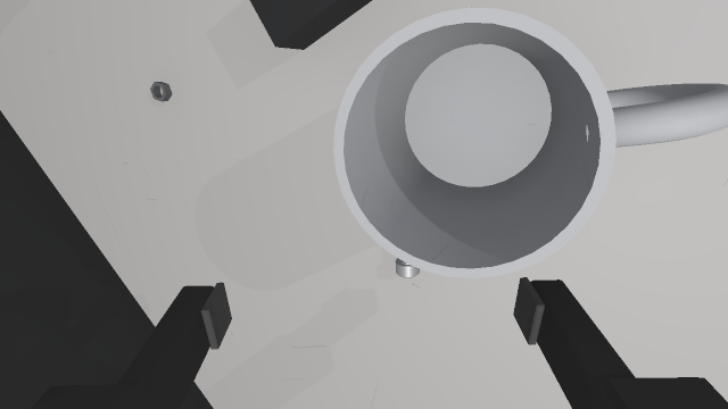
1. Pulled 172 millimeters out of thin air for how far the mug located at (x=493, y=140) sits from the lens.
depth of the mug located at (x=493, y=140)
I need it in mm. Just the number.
169
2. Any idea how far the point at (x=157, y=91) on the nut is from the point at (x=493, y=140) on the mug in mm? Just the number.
185
